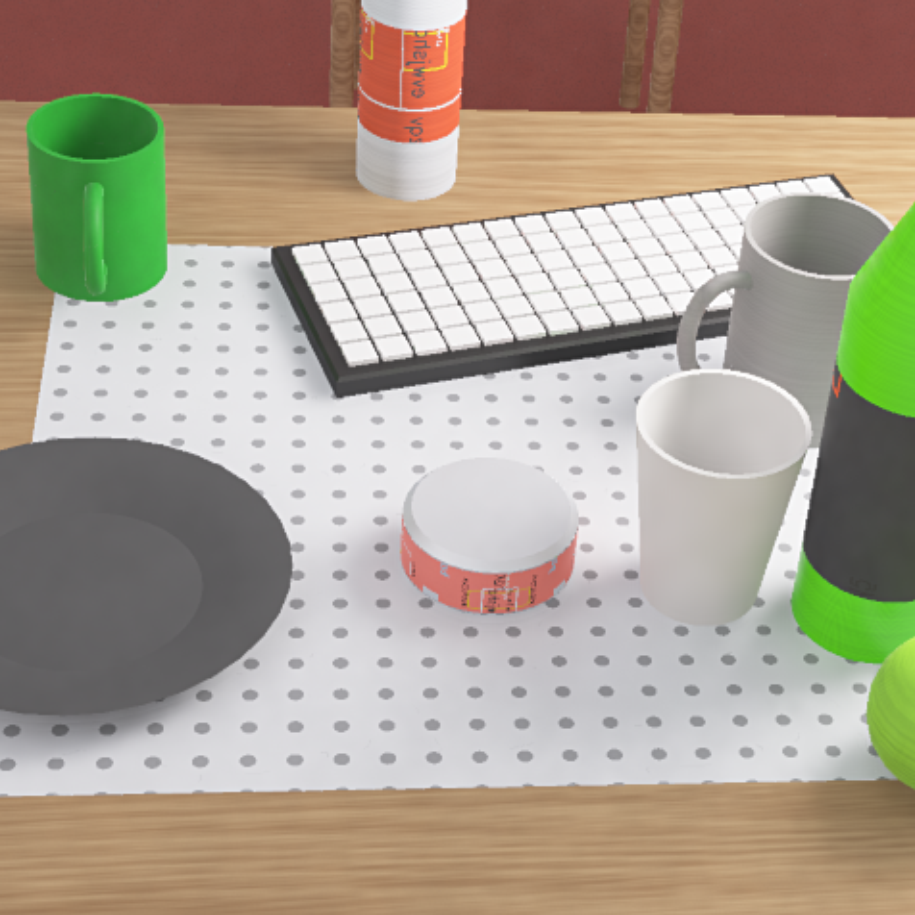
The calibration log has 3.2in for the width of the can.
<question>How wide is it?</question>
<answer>3.2in</answer>
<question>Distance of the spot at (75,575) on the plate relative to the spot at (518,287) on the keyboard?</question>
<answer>About 12.4in</answer>
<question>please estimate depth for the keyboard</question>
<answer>About 50.8in</answer>
